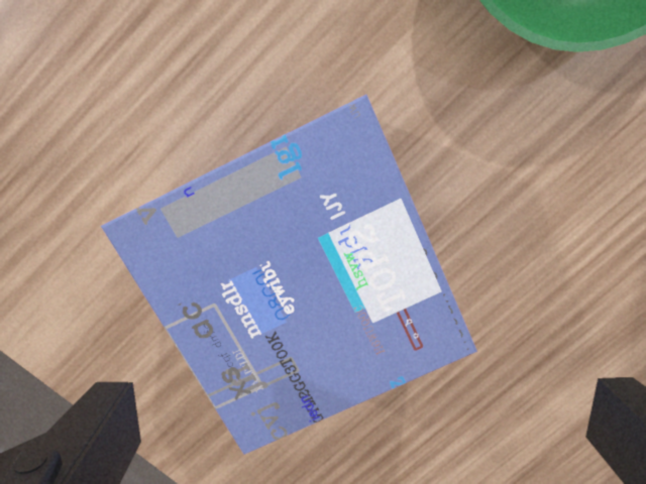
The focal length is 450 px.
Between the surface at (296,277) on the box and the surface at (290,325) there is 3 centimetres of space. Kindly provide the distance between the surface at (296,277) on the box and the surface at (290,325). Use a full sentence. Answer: Between the surface at (296,277) on the box and the surface at (290,325), the distance is 3 centimetres.
